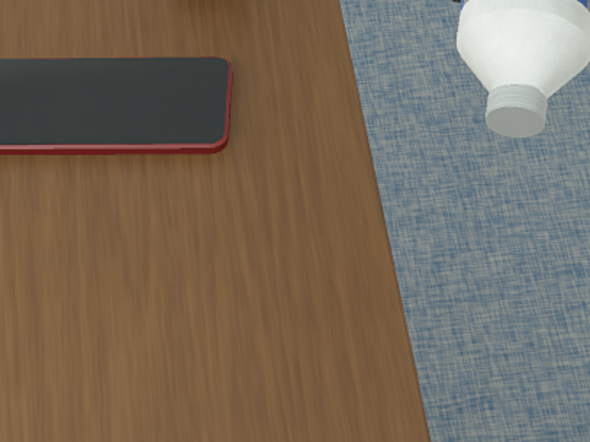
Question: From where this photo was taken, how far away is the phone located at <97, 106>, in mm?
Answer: Estimated at 1032 mm.

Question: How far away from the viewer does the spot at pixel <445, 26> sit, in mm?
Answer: The spot at pixel <445, 26> sits about 2182 mm away.

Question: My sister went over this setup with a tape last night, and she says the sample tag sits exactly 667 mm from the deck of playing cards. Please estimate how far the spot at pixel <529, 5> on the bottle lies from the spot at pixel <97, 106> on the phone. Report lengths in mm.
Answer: Just about 270 mm.

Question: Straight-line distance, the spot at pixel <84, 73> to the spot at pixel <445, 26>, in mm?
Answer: The distance is about 1181 mm.

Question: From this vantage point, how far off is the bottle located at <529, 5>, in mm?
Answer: It's roughly 897 mm from the lens.

